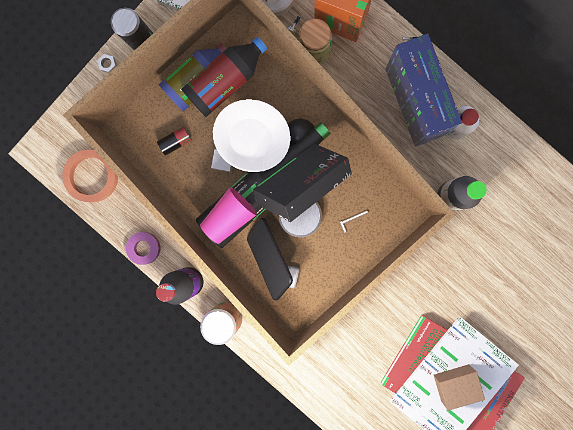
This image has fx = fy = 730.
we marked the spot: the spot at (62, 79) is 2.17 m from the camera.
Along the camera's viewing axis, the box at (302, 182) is 1.29 m out.
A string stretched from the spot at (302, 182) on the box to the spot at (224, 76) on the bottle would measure 0.25 m.
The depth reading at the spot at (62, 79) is 2.17 m.
